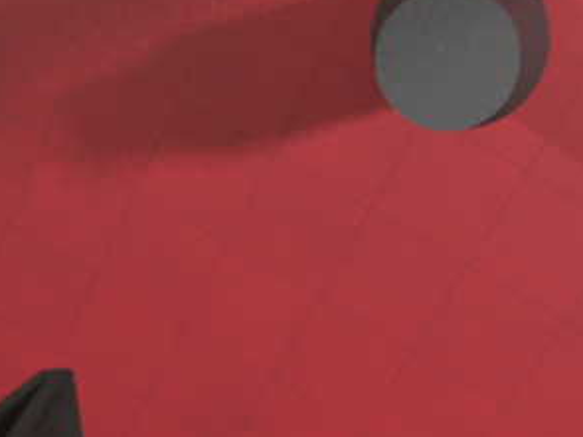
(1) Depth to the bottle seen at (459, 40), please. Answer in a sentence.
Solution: Seen from the camera, the bottle seen at (459, 40) lies at a depth of 6.9 inches.
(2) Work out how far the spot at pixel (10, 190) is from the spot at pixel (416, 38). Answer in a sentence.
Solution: As the crow flies, the spot at pixel (10, 190) to the spot at pixel (416, 38) is 9.4 inches.
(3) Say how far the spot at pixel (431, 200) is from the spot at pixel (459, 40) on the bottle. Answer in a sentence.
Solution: The Euclidean distance from the spot at pixel (459, 40) on the bottle to the spot at pixel (431, 200) measures 6 inches.
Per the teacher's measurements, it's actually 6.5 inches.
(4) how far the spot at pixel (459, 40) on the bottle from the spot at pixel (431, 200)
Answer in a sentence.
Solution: The distance from the spot at pixel (459, 40) on the bottle to the spot at pixel (431, 200) is 6.5 inches.
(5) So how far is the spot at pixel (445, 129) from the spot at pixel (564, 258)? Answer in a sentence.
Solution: In the real scene, the spot at pixel (445, 129) and the spot at pixel (564, 258) are separated by 6.7 inches, point to point.
